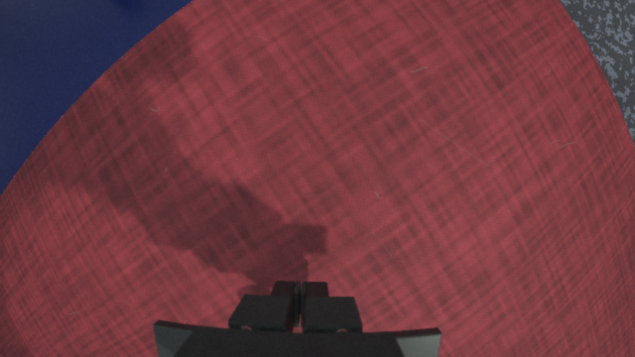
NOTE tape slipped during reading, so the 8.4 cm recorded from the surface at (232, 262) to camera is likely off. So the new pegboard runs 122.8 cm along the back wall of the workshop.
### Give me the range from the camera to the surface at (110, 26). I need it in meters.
1.137 m.

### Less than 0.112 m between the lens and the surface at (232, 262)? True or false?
False.

